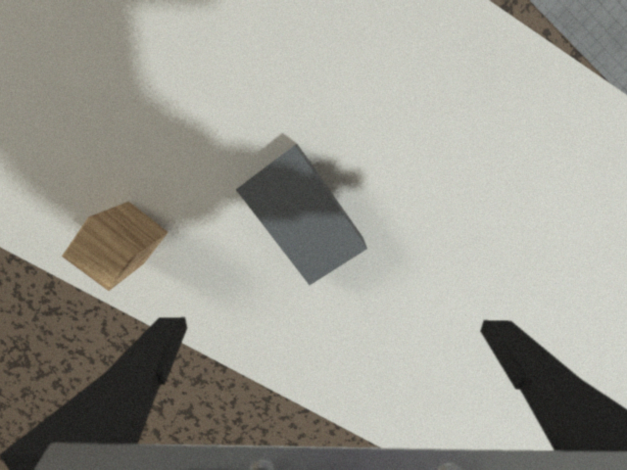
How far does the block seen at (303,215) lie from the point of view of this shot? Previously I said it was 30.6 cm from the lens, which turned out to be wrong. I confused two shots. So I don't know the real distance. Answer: 20.4 cm.
